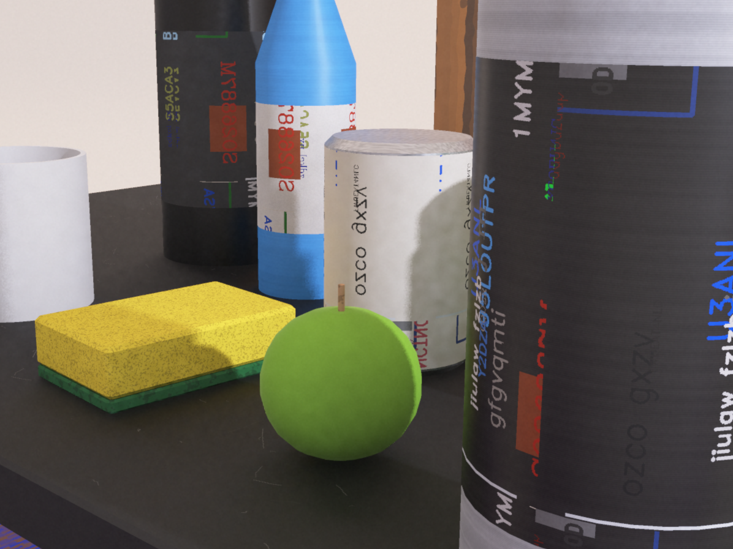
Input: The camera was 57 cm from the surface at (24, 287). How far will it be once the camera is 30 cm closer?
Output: 27 cm.
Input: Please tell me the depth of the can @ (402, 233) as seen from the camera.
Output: Around 47 cm.
